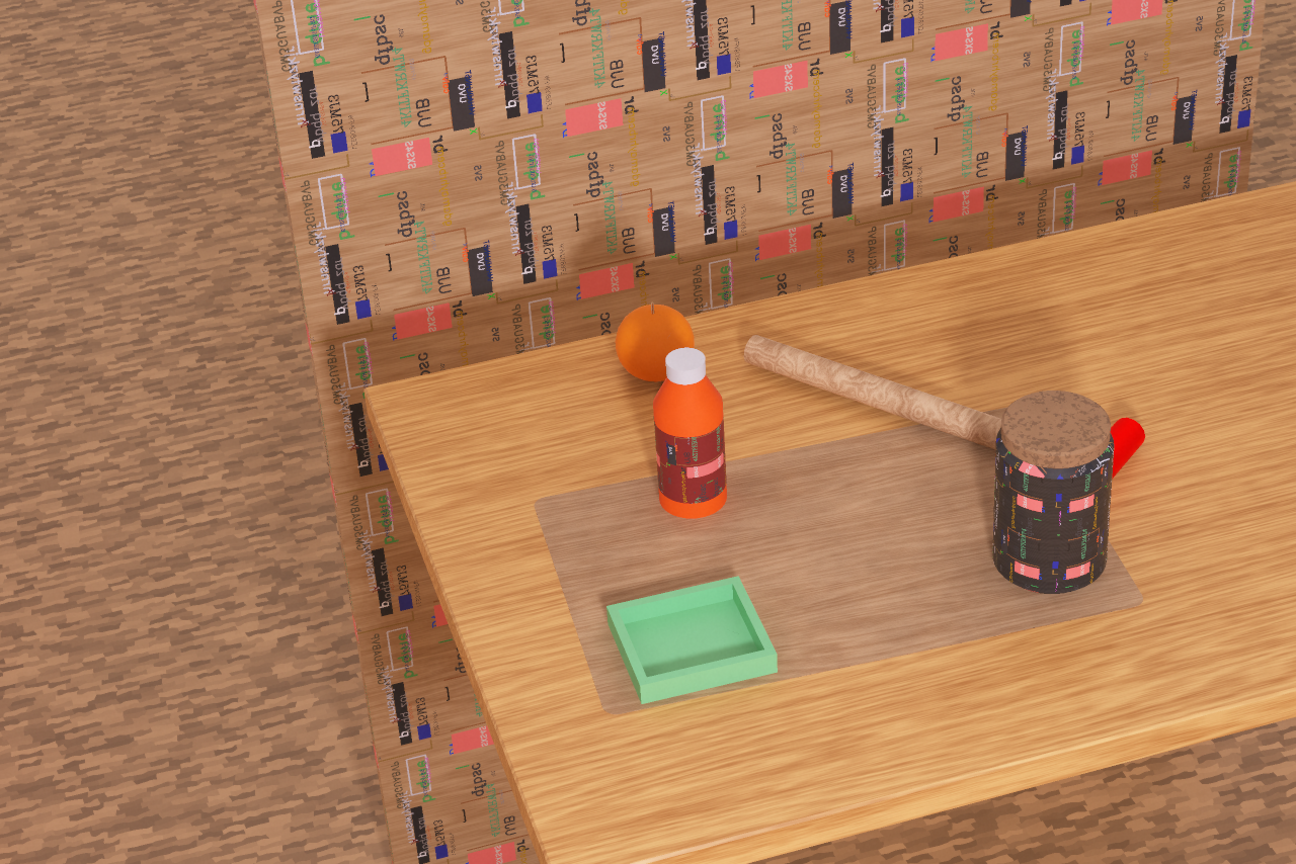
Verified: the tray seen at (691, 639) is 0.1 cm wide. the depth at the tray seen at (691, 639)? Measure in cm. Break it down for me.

0.1 cm can't be right, so I'll go by the picture.
Real size ≈ 10.5 cm
Edge pixels: (621, 655), (760, 622)
Size in pixels = √((760 − 621)² + (655 − 622)²) = 143 px
Focal length ≈ 2670 px
Distance = focal length × real size / size in pixels = 2670 × 10.5 / 143 = 196.0 cm
